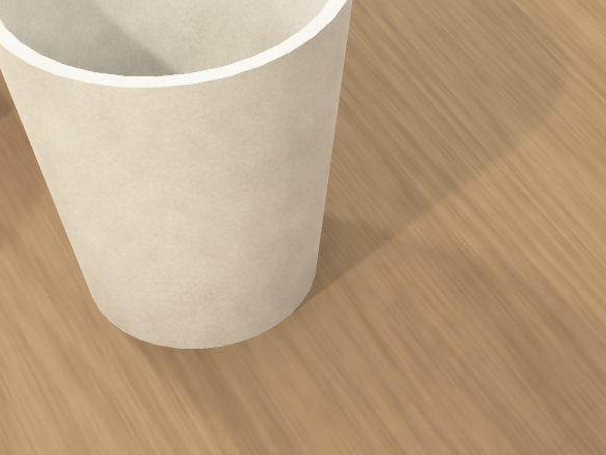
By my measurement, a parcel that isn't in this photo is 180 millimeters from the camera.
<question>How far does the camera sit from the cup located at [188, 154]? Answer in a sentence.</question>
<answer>The camera sees the cup located at [188, 154] at a depth of 310 millimeters.</answer>
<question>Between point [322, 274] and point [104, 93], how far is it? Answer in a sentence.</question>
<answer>A straight line from point [104, 93] to point [322, 274] would be 89 millimeters long.</answer>
